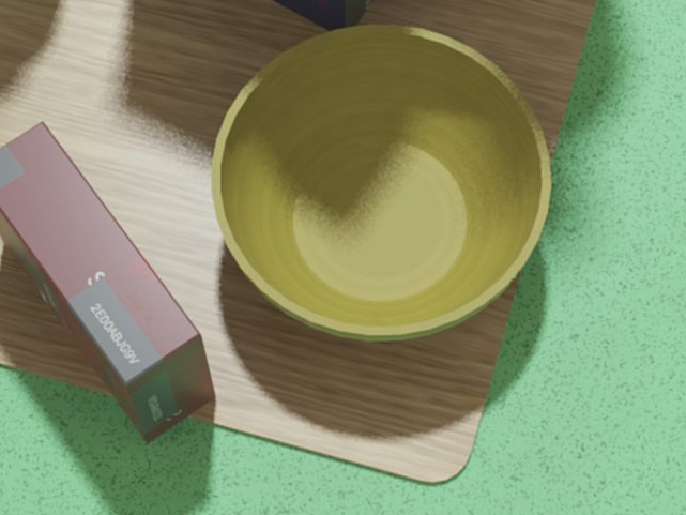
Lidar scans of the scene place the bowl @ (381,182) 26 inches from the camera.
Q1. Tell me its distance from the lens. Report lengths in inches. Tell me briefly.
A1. The camera depth at the bowl @ (381,182) is 26 inches.

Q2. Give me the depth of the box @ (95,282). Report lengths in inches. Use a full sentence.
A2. In camera coordinates, the box @ (95,282) has a depth of 23 inches.

